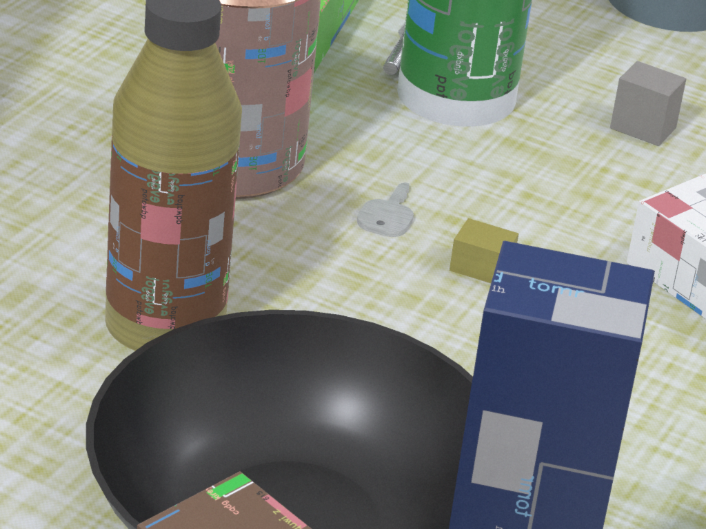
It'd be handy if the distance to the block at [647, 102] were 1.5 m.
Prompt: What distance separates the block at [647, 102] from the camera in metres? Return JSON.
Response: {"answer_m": 1.14}

